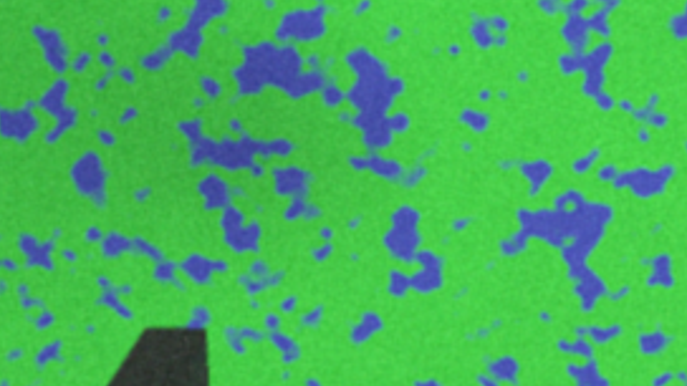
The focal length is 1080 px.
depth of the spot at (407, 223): 24 cm.
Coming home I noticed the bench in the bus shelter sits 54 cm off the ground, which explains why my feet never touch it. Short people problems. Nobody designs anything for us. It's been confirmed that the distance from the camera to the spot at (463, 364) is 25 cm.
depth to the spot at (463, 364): 25 cm.
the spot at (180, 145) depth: 24 cm.
